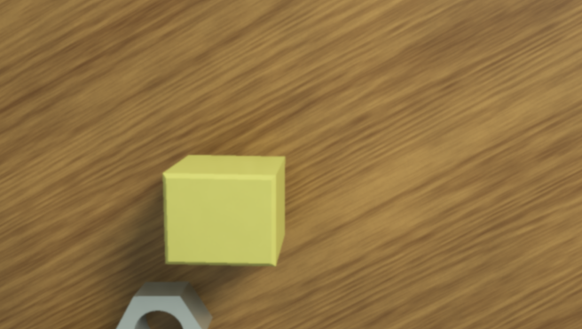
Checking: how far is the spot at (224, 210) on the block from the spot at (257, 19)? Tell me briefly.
Just about 80 mm.
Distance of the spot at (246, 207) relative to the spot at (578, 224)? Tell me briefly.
Roughly 139 mm.
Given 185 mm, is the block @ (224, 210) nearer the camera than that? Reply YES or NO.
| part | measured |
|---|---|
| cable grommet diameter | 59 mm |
NO
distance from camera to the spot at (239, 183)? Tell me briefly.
I'd say 226 mm.
